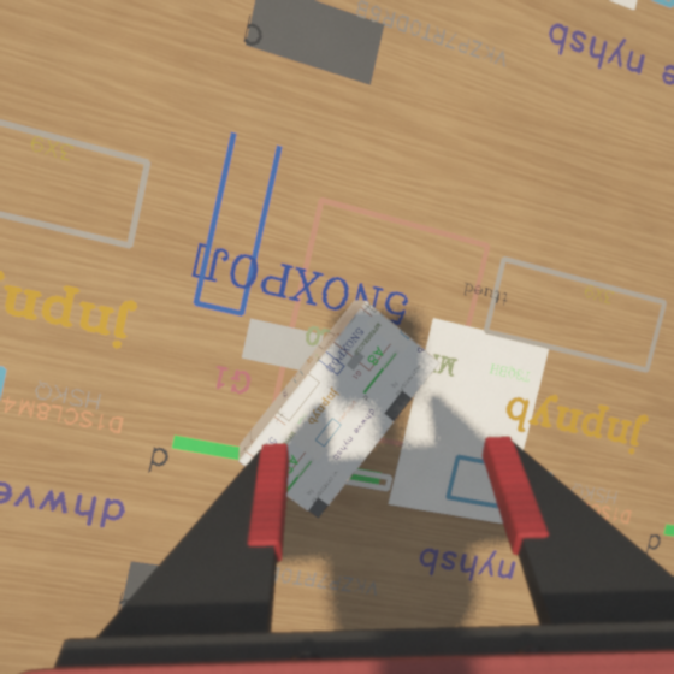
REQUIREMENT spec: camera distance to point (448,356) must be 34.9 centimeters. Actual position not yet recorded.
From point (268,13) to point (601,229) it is 20.8 centimeters.
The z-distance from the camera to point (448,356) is 28.7 centimeters.
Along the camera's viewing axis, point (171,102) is 25.3 centimeters out.
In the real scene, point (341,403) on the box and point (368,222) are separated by 9.5 centimeters, point to point.
